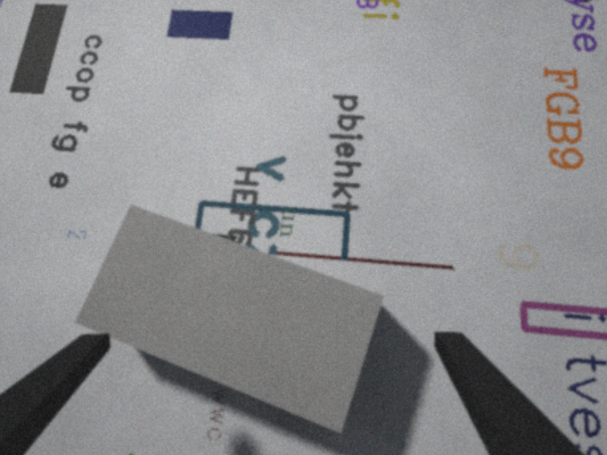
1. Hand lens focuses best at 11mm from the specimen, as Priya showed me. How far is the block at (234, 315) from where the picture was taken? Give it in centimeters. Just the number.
12.3
